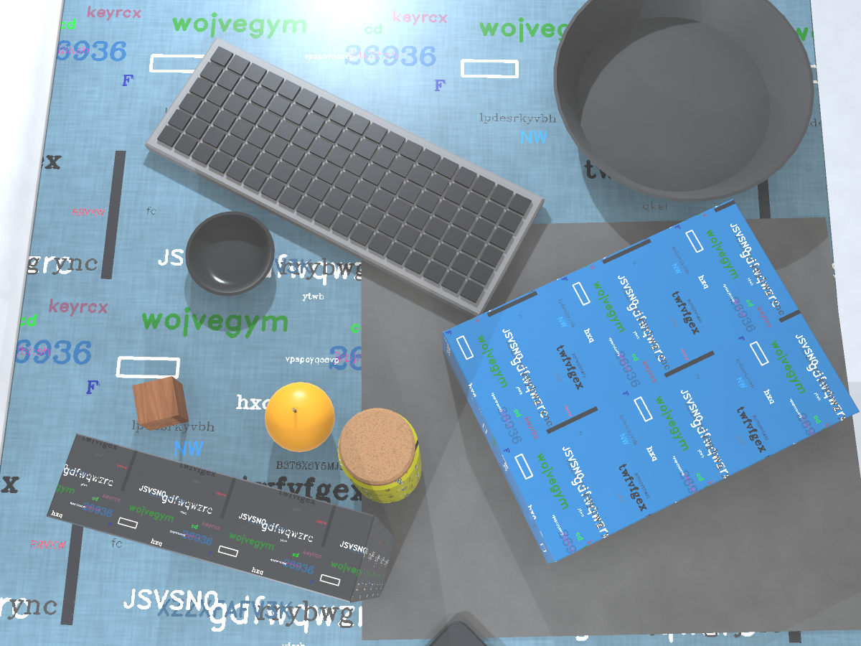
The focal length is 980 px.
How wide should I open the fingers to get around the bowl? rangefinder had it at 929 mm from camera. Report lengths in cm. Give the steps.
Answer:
Distance from the camera = 92.9 cm, as given
Edges: (186, 253), (274, 253)
Size in the image = 274 - 186 = 88 px
Real size = distance from the camera × size in the image / focal length = 92.9 × 88 / 980 = 8.3 cm
